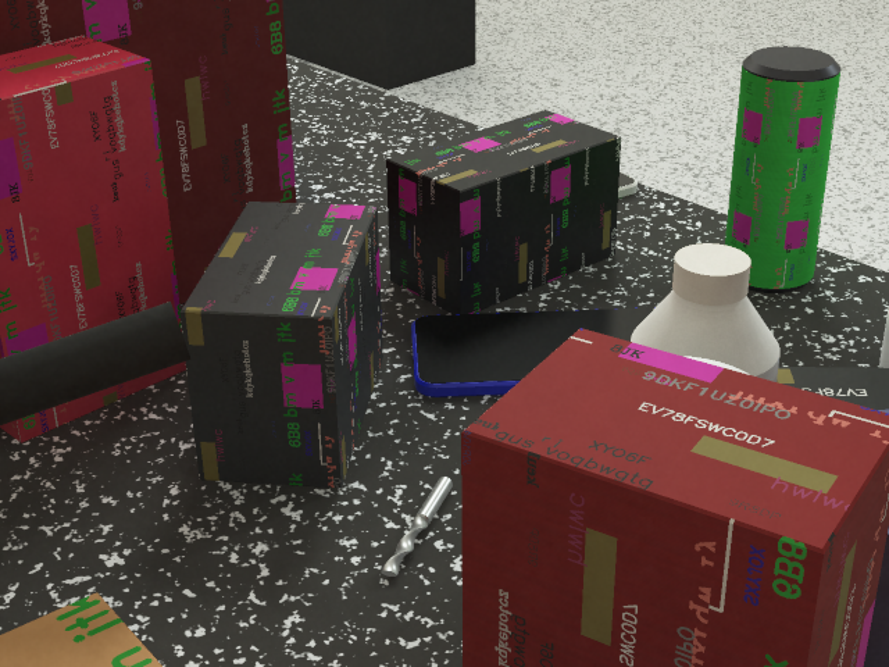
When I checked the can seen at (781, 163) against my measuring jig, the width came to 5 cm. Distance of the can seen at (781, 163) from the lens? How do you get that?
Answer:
True size: about 5.0 cm (given)
Edge pixels: (732, 164), (825, 174)
Size in pixels = sqrt((825 - 732)^2 + (174 - 164)^2) = 94 px
Focal length: about 1360 px
Depth = focal length * true size / size in pixels = 1360 * 5.0 / 94 = 72.3 cm
